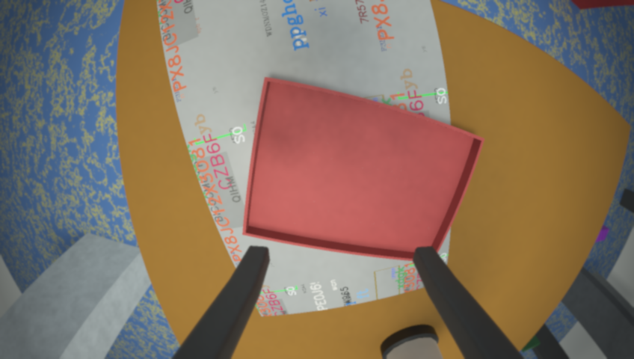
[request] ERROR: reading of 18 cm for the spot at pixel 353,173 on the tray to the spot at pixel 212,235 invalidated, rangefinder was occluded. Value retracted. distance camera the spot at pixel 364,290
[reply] 25.4 cm
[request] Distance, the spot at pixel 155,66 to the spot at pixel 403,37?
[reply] 21.1 cm
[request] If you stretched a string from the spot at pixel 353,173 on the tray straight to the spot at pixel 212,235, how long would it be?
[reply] 14.9 cm
